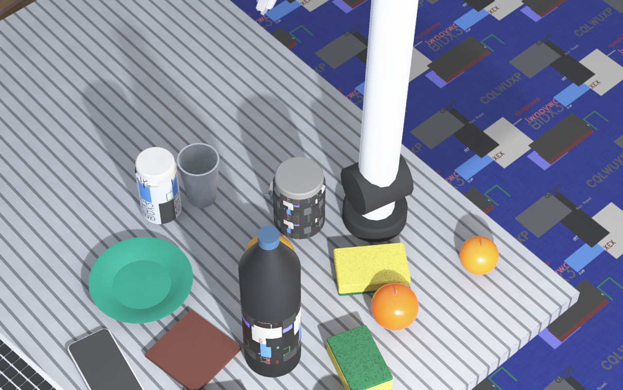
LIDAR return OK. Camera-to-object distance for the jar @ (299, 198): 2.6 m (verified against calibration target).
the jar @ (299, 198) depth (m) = 2.6
